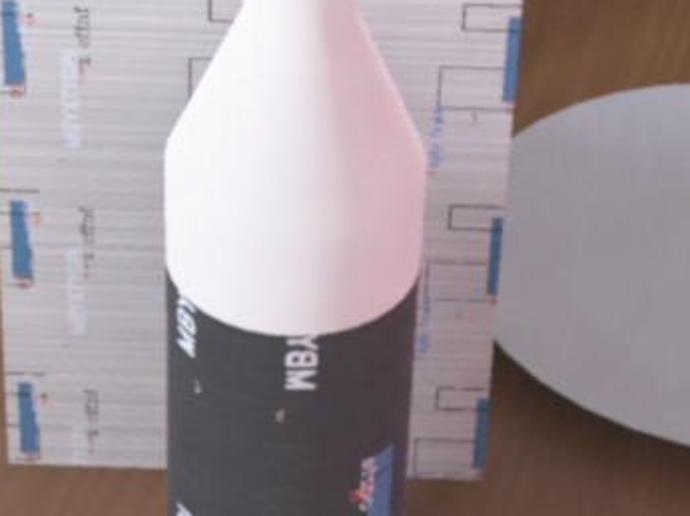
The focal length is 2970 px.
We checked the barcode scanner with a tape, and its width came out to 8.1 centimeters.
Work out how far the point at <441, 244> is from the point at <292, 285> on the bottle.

13 centimeters

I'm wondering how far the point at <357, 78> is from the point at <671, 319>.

30.1 centimeters

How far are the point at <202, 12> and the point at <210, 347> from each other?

10.9 centimeters

